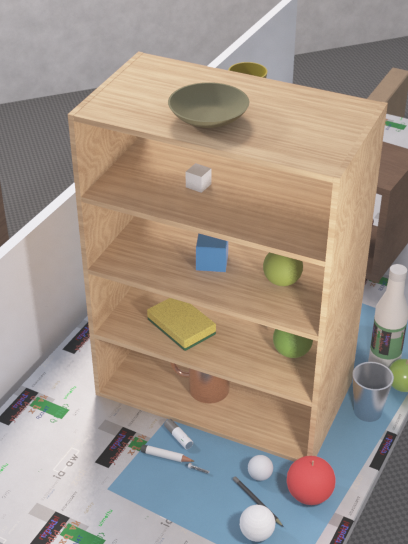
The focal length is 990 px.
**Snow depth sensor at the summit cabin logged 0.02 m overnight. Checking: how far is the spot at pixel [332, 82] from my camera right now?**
4.06 m.

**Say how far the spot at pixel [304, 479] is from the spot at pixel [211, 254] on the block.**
roughly 0.39 m

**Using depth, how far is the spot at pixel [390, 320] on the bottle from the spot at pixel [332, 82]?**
My estimate is 2.44 m.

